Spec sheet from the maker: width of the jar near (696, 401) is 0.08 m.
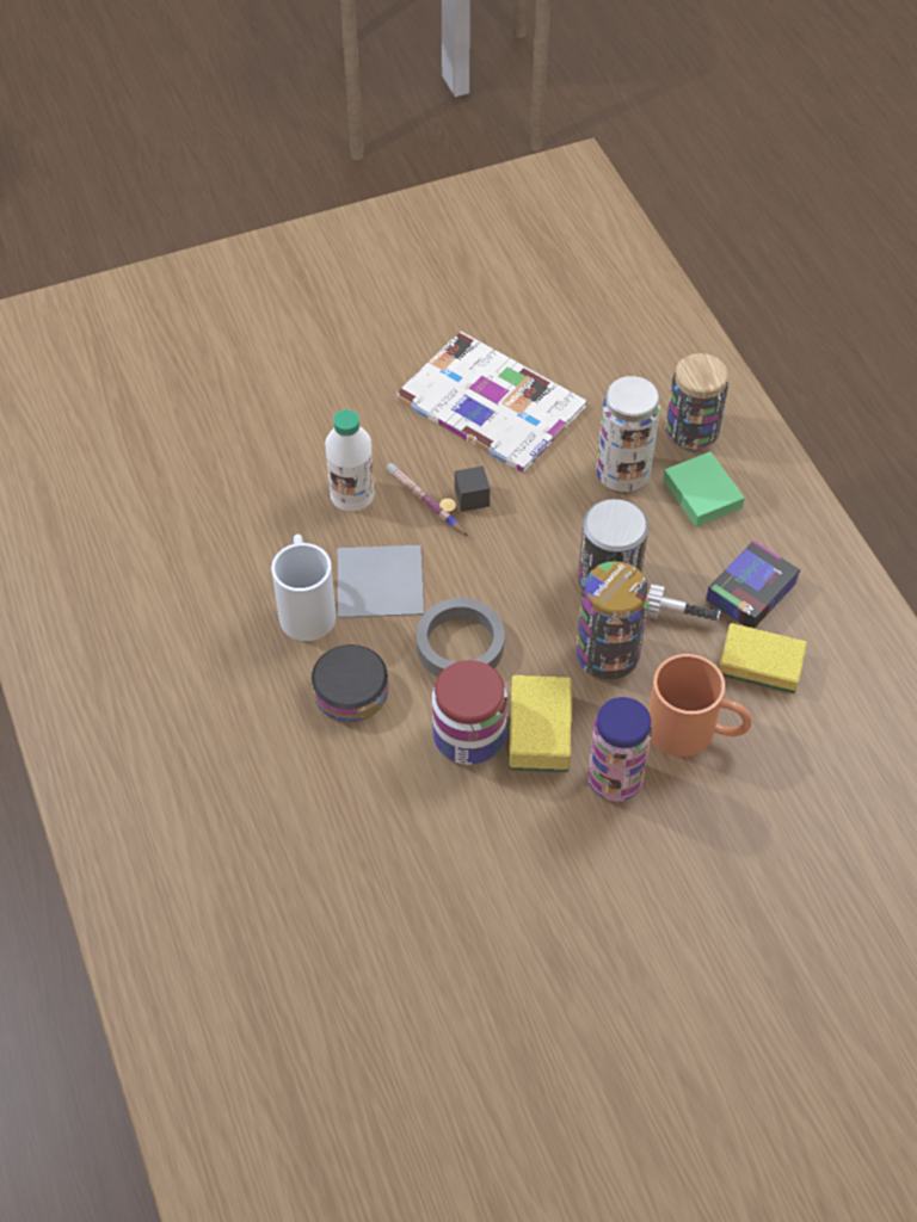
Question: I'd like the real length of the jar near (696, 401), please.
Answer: 0.15 m.

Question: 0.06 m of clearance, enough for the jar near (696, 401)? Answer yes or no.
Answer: no

